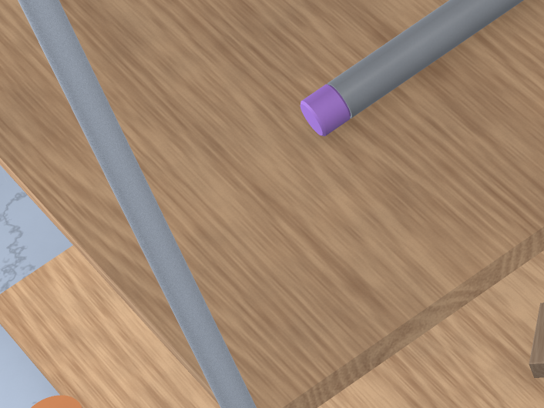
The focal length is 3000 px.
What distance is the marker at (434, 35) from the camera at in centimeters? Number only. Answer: 125.8
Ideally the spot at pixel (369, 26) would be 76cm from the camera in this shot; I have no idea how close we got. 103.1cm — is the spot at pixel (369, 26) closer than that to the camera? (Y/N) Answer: N.
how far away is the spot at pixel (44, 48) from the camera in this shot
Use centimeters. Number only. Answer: 101.1
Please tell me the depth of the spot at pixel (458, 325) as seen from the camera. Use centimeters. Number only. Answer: 160.5
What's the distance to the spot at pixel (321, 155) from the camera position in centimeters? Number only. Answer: 125
